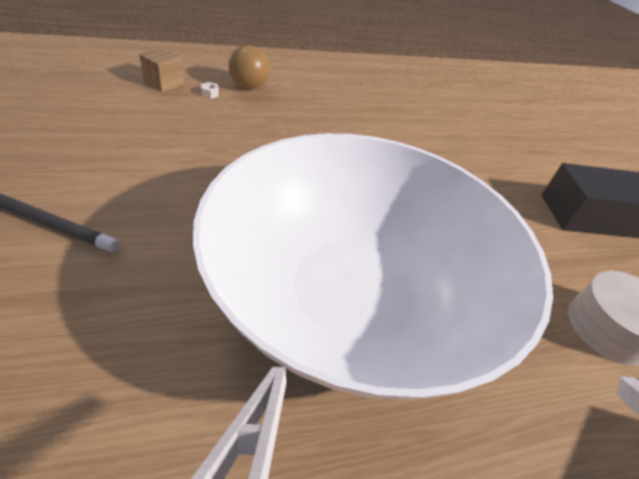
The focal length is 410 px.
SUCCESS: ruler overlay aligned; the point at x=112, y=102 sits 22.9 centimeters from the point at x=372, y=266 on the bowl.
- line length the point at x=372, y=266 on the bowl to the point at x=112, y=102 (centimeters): 22.9
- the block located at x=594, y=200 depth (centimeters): 24.4
